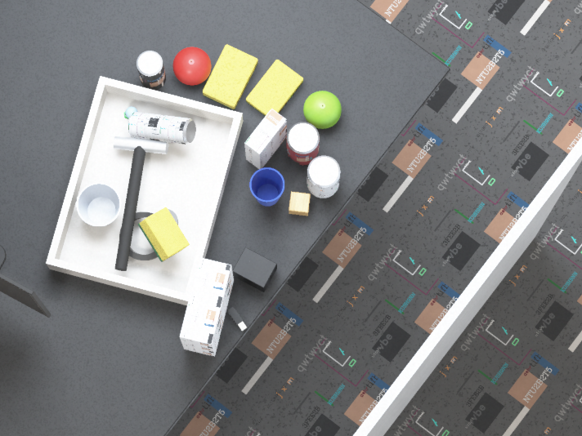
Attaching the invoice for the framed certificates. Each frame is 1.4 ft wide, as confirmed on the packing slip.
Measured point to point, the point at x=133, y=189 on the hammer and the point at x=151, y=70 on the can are 0.8 ft apart.
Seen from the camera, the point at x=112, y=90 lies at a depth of 15.9 ft.
